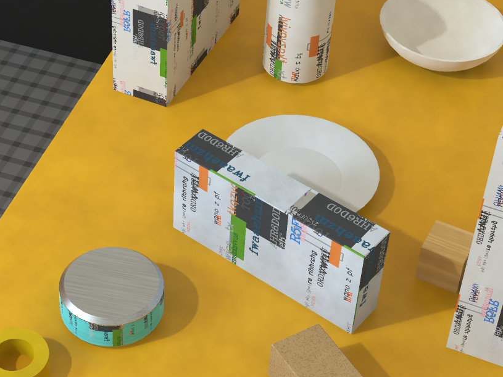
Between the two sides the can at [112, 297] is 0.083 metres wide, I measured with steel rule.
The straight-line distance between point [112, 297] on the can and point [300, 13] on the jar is 0.356 metres.
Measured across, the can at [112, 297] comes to 0.083 metres.
